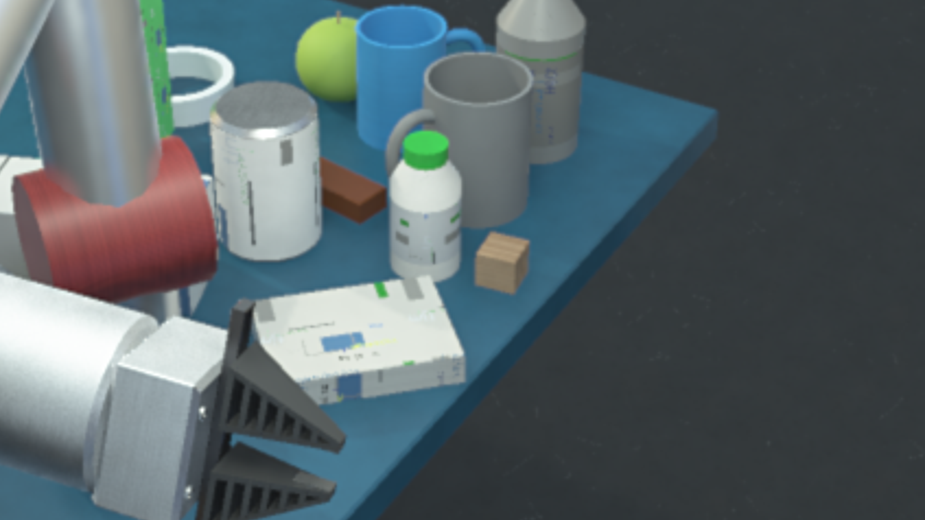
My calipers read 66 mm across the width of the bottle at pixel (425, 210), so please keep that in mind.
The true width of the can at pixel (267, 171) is 101 mm.
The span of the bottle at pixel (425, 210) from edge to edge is 66 mm.
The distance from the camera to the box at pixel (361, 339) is 1403 mm.
